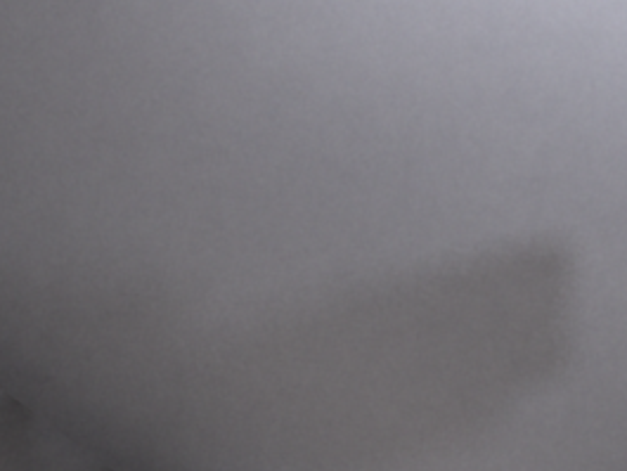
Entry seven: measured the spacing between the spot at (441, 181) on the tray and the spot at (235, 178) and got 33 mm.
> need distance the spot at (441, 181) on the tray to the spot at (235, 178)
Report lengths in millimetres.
33 mm
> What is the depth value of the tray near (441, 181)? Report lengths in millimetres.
201 mm
